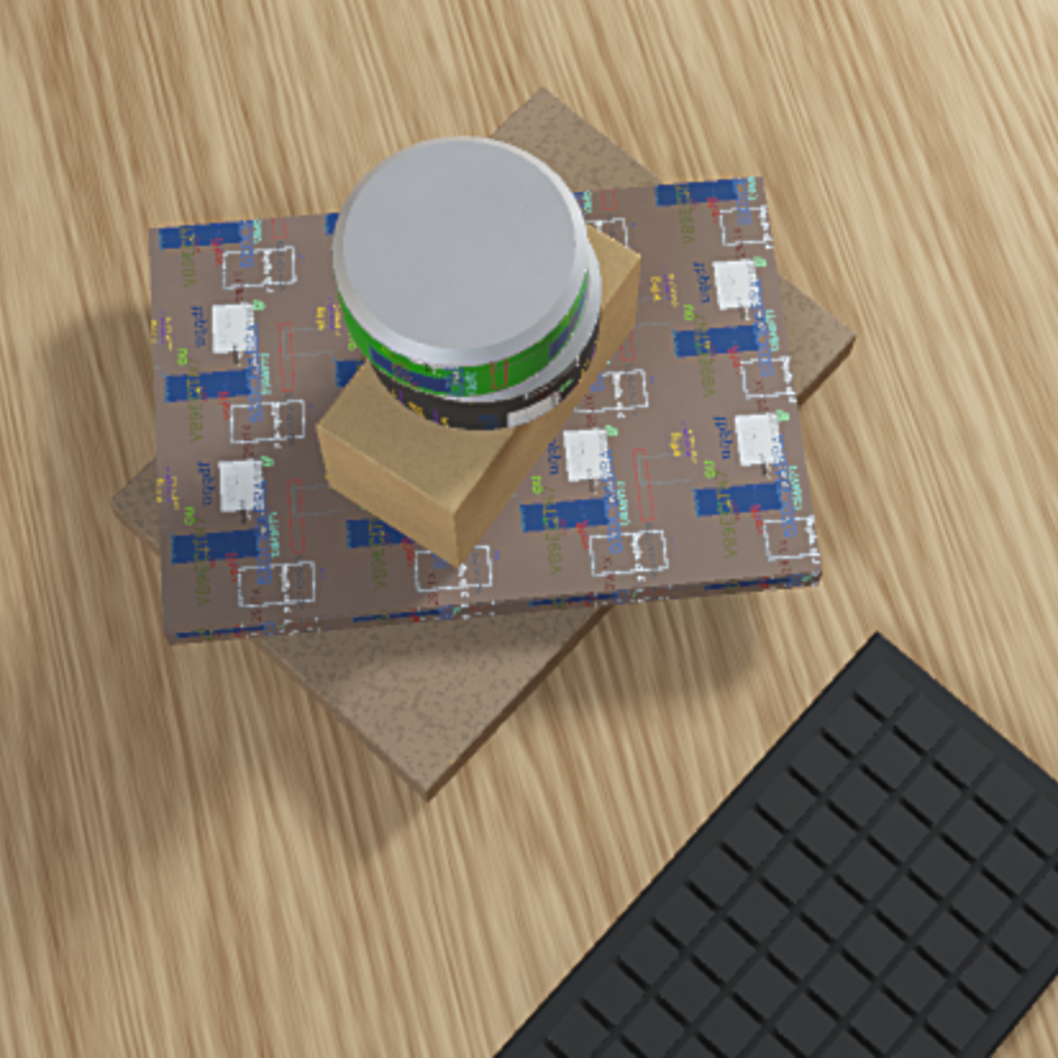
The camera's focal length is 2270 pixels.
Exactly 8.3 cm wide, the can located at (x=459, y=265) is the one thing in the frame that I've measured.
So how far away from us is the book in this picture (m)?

0.86

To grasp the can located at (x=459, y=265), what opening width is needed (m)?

0.083

